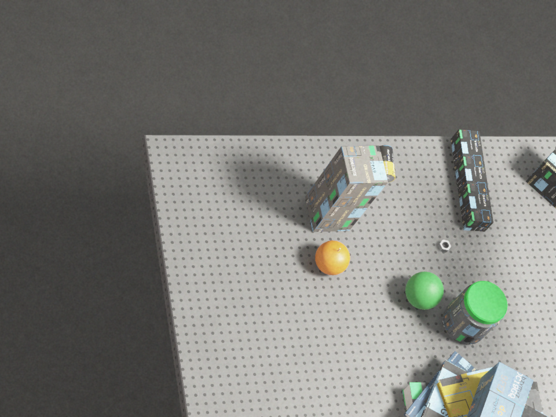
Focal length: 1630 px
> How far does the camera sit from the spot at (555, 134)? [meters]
4.32 m
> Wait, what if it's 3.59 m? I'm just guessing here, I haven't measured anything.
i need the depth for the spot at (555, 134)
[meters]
4.32 m
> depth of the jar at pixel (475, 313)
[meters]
2.77 m
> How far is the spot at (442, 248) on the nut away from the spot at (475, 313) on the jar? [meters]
0.19 m
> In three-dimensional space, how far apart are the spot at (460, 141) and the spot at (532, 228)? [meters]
0.21 m
